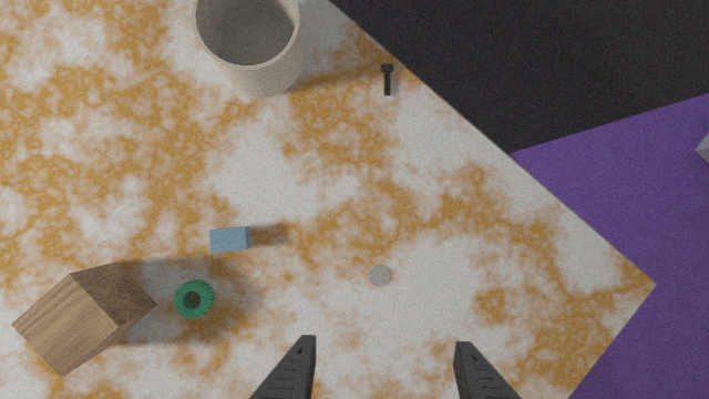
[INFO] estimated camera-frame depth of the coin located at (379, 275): 422 mm
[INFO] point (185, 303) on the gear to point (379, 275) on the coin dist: 164 mm
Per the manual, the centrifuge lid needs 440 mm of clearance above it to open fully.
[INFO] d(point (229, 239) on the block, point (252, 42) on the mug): 170 mm
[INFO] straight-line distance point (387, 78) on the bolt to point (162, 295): 267 mm
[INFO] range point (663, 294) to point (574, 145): 480 mm
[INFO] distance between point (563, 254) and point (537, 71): 541 mm
